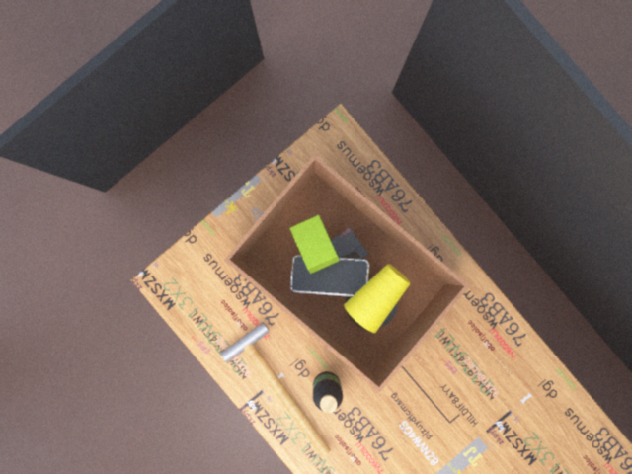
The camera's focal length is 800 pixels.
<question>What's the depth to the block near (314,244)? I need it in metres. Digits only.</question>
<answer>1.52</answer>
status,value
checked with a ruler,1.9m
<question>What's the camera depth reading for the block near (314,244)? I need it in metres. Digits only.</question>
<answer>1.9</answer>
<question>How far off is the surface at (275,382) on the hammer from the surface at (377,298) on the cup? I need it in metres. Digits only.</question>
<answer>0.42</answer>
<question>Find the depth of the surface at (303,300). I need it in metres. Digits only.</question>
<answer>2.12</answer>
